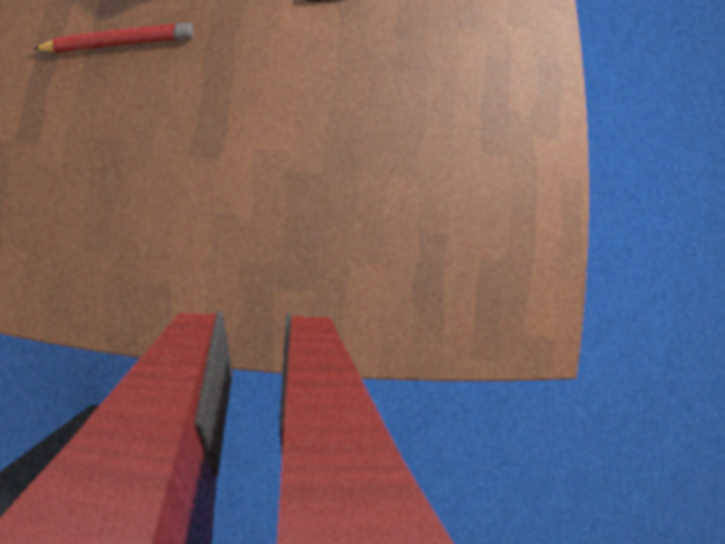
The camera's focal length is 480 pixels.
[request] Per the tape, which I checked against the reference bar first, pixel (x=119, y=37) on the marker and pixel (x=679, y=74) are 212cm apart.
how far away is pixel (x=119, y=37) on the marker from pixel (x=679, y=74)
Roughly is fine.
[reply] 212cm
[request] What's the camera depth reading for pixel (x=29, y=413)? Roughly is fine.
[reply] 115cm
